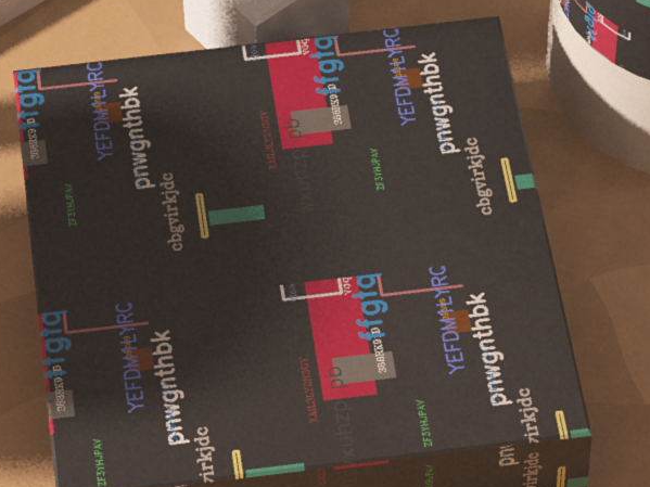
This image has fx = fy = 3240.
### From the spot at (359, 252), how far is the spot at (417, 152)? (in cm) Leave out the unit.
3.7

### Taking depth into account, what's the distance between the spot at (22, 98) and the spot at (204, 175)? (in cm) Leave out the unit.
5.8

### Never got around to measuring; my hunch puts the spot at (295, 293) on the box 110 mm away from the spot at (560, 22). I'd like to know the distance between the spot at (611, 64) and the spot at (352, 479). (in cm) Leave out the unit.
14.6

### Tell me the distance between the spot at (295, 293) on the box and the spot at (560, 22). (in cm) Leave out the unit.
11.9

